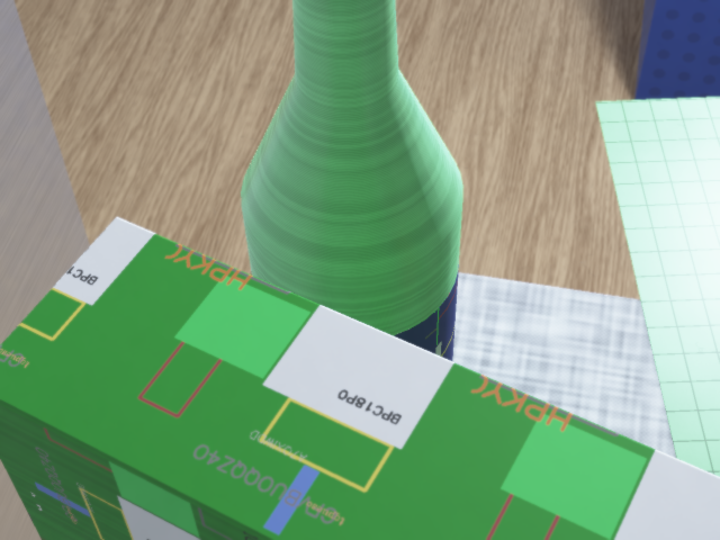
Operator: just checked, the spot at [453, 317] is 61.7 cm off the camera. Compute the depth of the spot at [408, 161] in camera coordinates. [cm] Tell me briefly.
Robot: 51.5 cm.
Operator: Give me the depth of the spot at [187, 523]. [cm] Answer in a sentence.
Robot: The depth is 31.5 cm.
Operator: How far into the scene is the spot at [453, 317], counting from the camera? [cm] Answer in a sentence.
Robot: That's 61.7 cm.
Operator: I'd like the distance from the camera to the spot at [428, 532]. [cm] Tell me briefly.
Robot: Depth: 29.5 cm.
